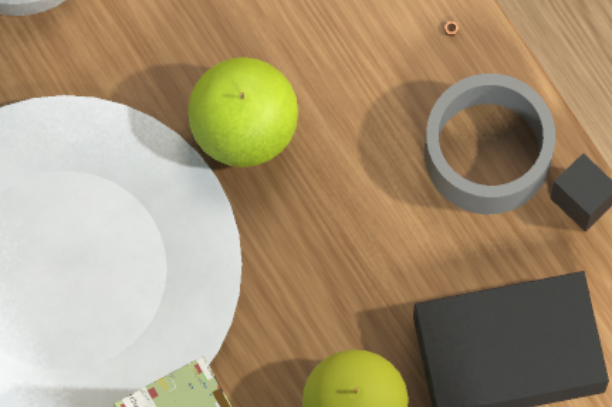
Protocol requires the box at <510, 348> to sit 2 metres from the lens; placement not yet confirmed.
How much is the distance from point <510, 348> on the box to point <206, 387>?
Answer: 0.24 metres
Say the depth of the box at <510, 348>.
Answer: 2.73 metres
